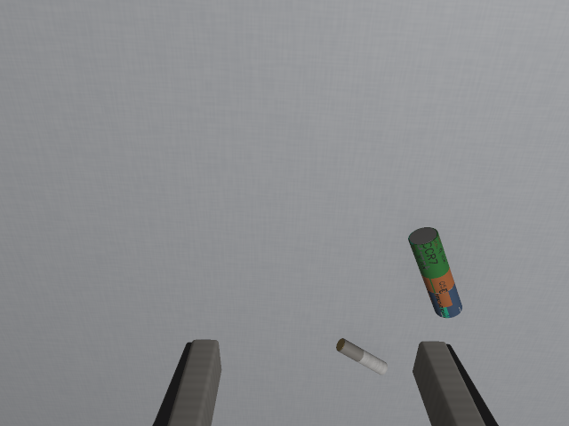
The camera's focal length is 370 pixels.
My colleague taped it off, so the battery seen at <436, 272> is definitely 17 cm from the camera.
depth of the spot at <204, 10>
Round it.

13 cm.

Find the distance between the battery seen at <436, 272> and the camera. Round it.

17 cm.

